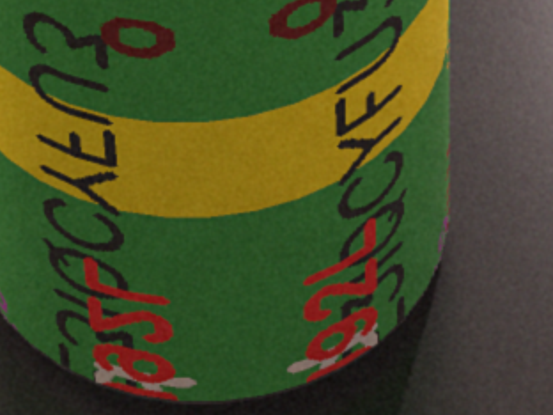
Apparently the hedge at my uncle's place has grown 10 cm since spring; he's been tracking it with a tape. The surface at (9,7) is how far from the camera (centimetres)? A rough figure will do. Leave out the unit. 62
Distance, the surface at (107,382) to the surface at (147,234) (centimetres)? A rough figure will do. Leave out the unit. 4
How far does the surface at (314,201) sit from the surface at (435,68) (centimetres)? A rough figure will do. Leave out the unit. 3
